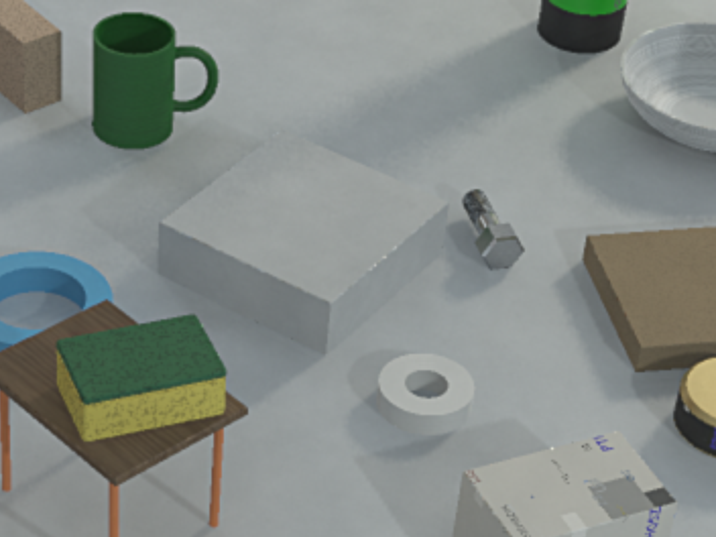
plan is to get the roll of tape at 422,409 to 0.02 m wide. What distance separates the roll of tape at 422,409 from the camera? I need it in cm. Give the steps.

Real size ≈ 7.0 cm
Opposite edges: (377, 394), (472, 394)
Size in the image = 472 - 377 = 95 px
Focal length ≈ 2210 px
Distance = focal length × real size / size in the image = 2210 × 7.0 / 95 = 162.8 cm
